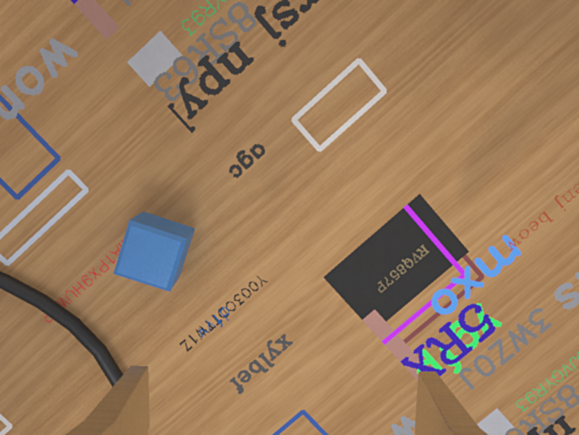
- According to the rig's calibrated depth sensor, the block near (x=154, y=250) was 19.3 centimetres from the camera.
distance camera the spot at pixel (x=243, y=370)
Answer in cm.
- 22.6 centimetres
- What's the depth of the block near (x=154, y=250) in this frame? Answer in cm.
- 19.3 centimetres
